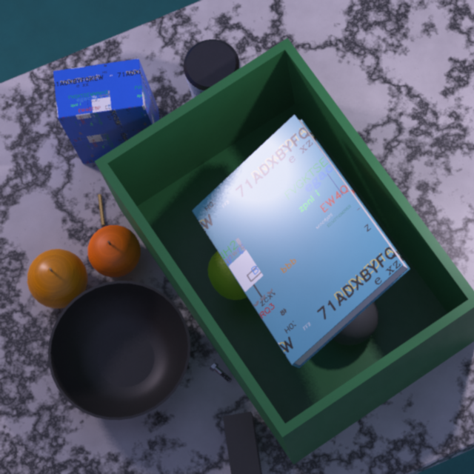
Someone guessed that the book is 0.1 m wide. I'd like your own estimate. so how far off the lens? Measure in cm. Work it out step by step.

Actual size ≈ 16.8 cm
Endpoints: (239, 283), (357, 197)
Size in pixels = √((357 − 239)² + (283 − 197)²) = 146 px
Focal length ≈ 1710 px
Distance from the camera = focal length × actual size / size in pixels = 1710 × 16.8 / 146 = 196.8 cm
